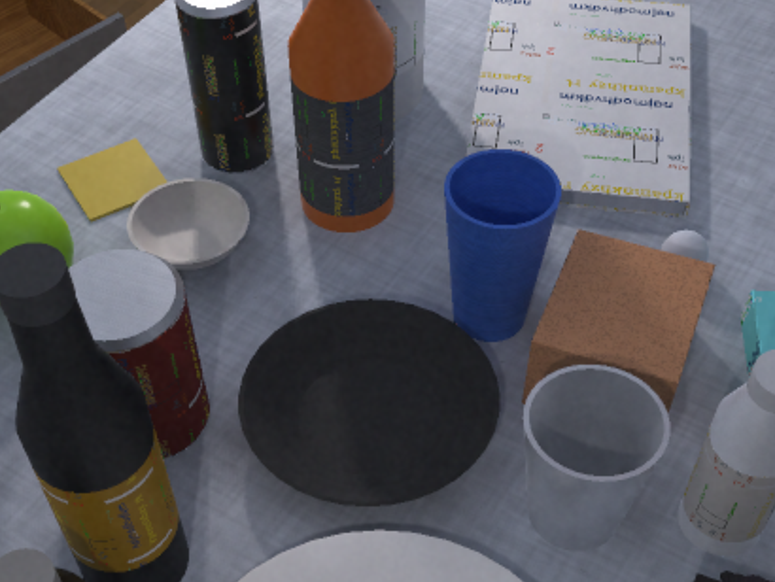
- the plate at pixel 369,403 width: 15 cm
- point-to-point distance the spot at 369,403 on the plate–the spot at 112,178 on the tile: 28 cm
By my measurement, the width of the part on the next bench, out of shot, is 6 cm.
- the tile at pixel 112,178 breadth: 6 cm
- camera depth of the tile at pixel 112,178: 81 cm
